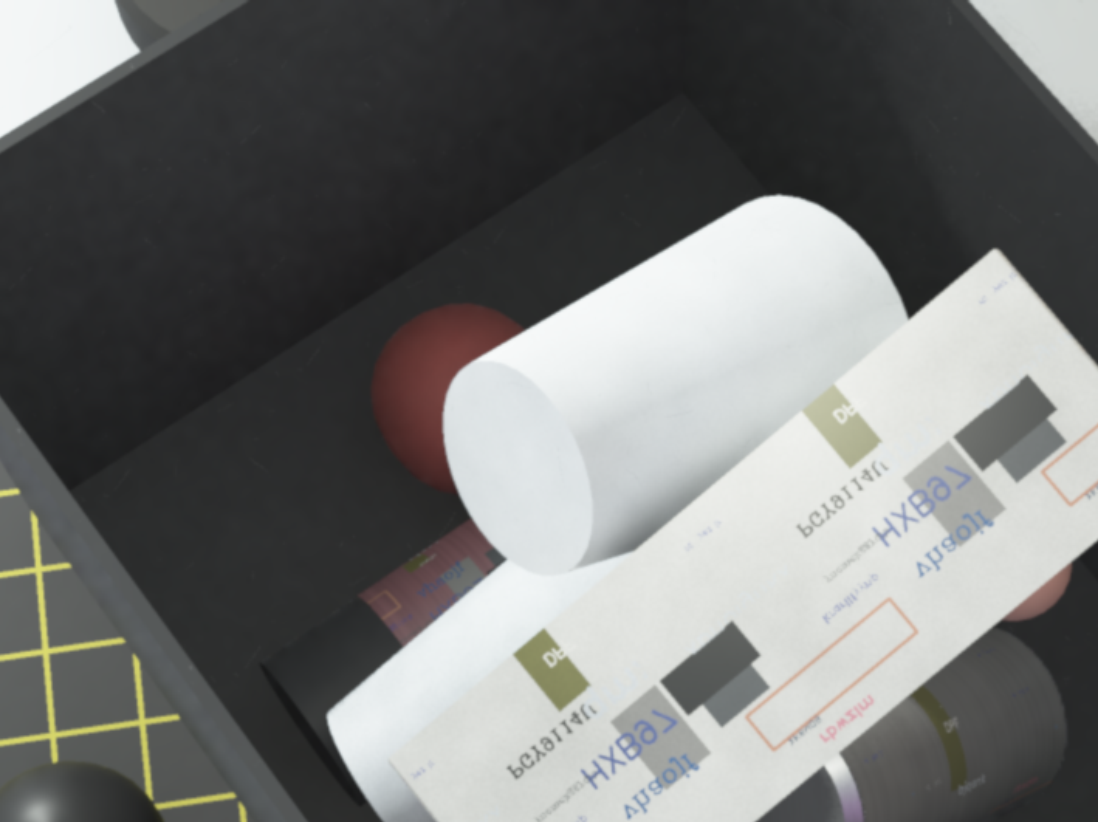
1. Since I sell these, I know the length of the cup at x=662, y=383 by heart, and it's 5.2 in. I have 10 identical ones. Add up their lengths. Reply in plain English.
That would be 52 in.
